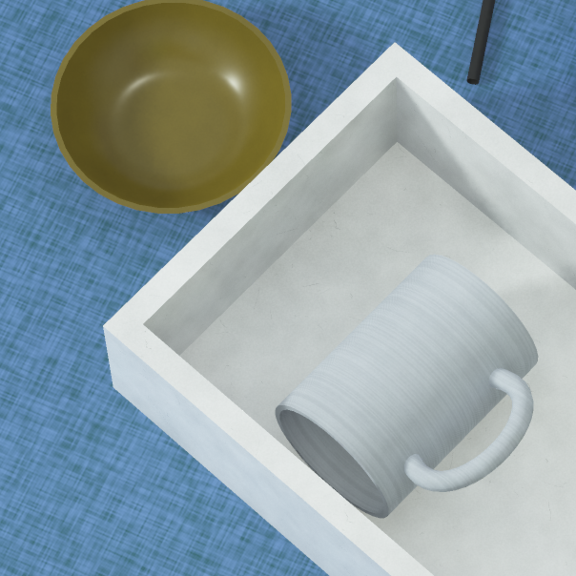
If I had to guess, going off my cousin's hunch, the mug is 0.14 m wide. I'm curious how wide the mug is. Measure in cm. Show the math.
Distance from the camera ≈ 205.9 cm
Edges: (334, 489), (512, 311)
Apparent size = √((512 − 334)² + (489 − 311)²) = 252 px
Focal length ≈ 4380 px
Physical size = distance from the camera × apparent size ÷ focal length = 205.9 × 252 ÷ 4380 = 11.8 cm
